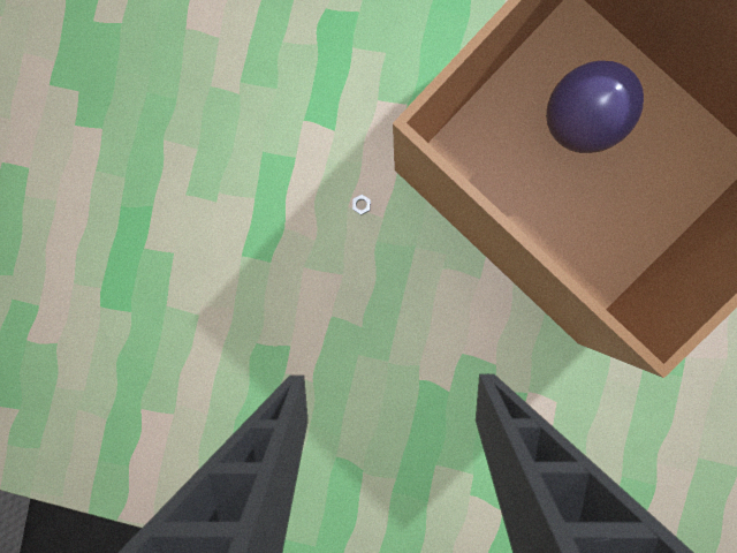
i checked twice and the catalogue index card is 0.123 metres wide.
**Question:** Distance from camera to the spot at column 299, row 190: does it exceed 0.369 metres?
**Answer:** No

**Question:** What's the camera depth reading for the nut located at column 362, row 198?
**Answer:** About 0.242 metres

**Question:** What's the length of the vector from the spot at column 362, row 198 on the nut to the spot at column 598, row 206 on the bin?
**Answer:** About 0.129 metres

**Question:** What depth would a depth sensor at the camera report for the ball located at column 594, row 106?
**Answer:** About 0.195 metres

